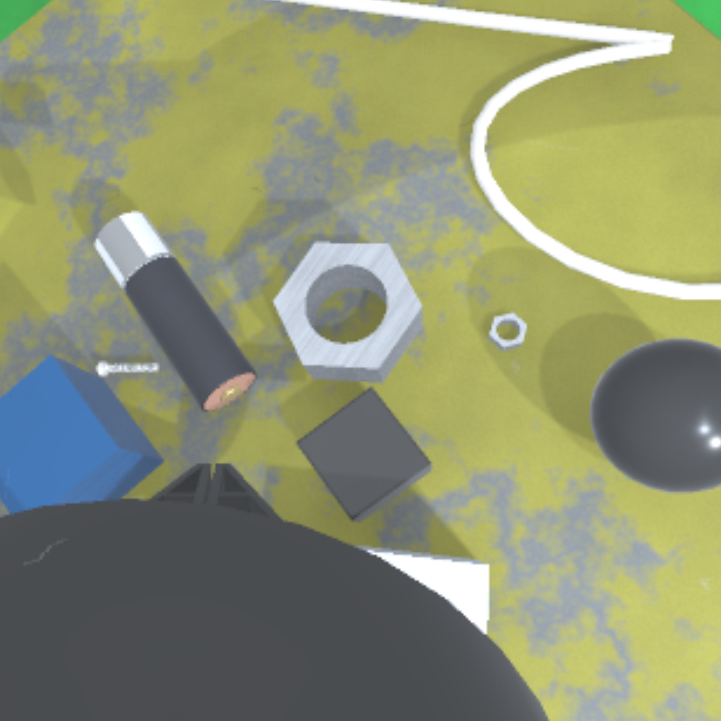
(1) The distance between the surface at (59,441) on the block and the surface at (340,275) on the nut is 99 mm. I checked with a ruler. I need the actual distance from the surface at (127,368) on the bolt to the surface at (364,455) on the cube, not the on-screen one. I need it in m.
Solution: 0.091 m.
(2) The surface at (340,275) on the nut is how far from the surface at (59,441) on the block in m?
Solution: 0.099 m.
